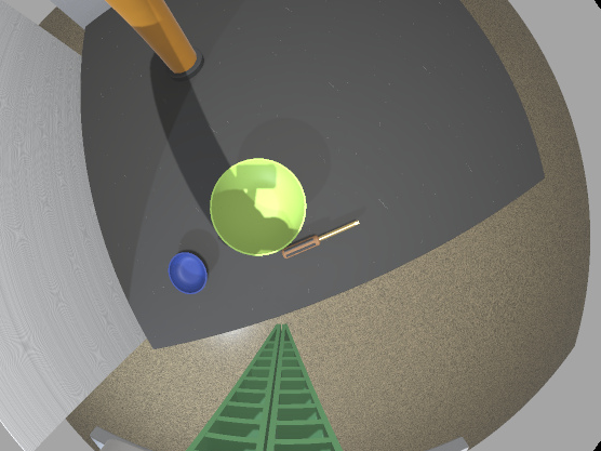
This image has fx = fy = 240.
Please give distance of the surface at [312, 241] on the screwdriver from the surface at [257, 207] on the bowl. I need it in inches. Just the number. 4.8
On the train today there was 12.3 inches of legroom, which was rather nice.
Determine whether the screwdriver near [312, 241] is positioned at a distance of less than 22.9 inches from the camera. Yes
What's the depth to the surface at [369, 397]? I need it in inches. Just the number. 59.6
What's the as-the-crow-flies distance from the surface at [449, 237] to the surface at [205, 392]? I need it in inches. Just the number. 76.6
